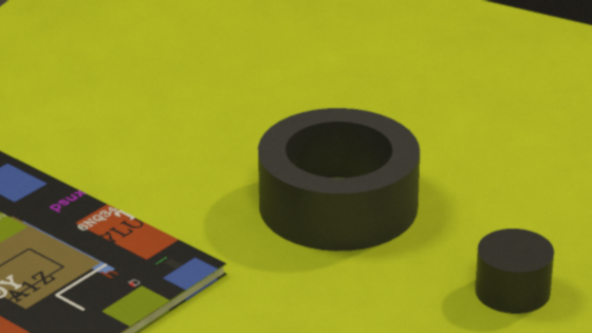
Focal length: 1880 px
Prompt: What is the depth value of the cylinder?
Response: 1.24 metres.

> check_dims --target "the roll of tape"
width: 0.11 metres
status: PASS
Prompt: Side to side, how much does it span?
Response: 0.11 metres.

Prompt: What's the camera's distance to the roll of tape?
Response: 1.26 metres.

